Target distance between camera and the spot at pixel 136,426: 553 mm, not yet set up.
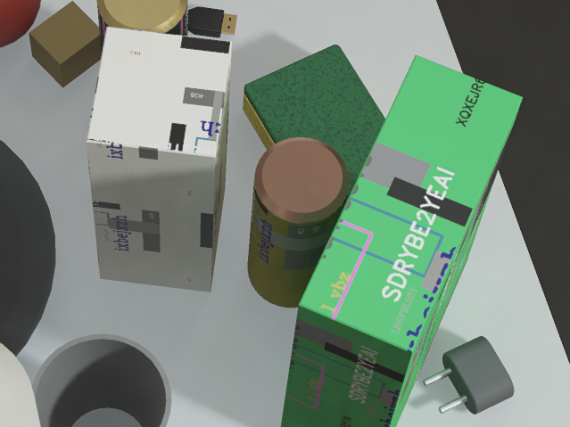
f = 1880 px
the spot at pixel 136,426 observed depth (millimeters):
1115
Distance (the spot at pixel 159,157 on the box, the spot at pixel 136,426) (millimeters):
198
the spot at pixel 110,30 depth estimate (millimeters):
1016
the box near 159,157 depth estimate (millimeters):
995
